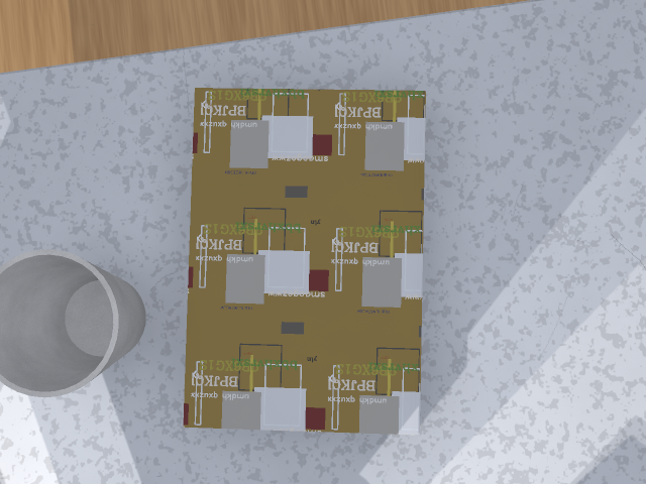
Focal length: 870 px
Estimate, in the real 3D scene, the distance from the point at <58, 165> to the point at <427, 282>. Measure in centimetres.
26 centimeters

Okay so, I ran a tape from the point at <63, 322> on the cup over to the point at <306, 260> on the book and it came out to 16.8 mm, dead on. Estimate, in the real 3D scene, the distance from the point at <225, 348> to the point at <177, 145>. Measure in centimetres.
14.1 centimeters

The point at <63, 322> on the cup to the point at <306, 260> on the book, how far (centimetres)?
16.8 mm can't be right. It looks like about 16.8 centimeters.

